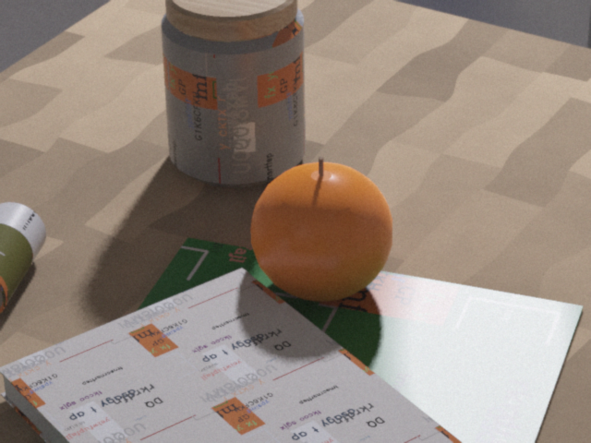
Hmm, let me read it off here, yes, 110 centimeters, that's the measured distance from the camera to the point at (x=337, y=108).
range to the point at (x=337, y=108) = 110 centimeters
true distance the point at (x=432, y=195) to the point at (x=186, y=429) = 25.3 centimeters
